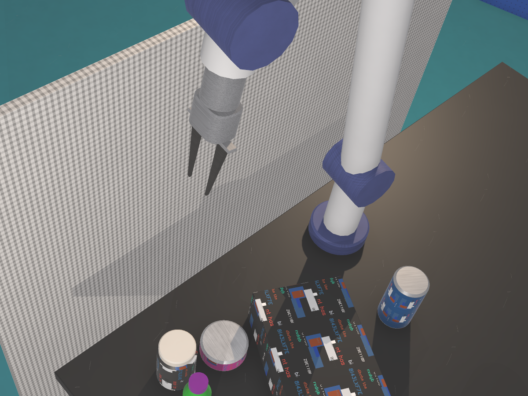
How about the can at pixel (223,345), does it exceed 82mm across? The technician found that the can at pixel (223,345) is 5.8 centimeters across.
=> nope
